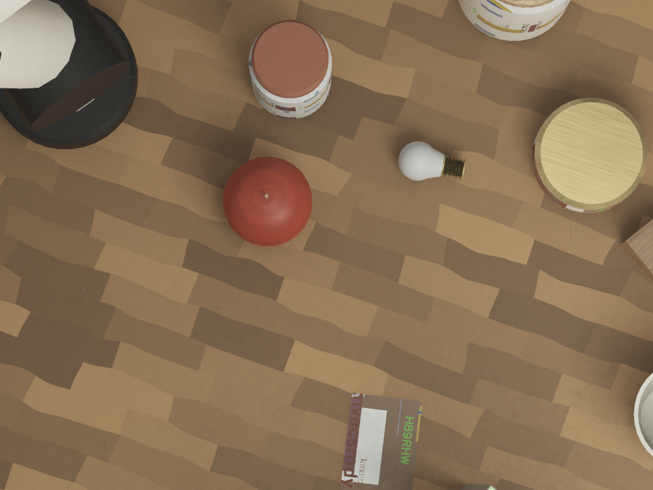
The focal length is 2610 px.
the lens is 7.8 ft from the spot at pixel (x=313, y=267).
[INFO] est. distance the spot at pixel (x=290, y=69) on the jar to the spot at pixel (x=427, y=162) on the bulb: 0.6 ft
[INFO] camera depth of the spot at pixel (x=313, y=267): 7.8 ft
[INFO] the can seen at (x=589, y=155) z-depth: 7.7 ft
